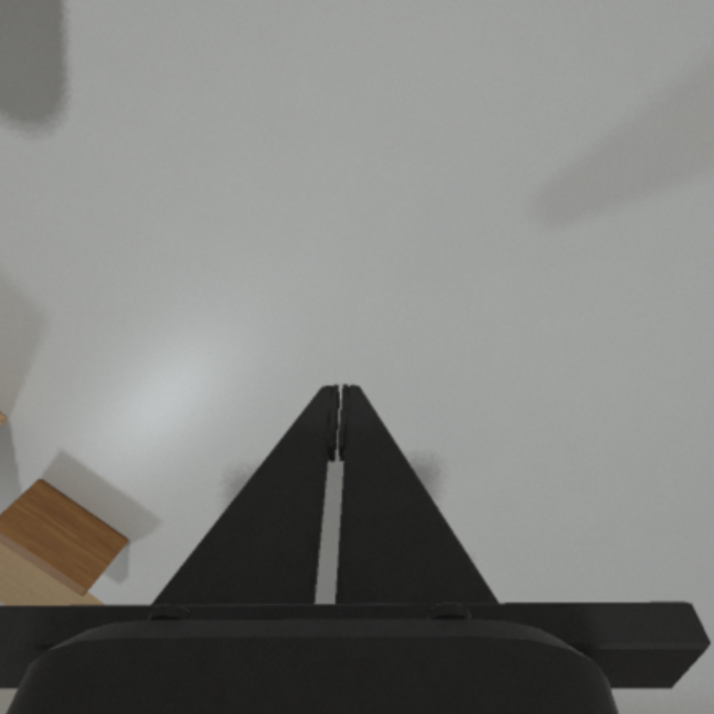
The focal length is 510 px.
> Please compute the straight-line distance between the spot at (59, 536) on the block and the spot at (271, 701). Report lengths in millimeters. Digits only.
275
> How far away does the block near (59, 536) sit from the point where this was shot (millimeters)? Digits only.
272
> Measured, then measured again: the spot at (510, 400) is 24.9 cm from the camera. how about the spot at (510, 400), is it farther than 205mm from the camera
yes
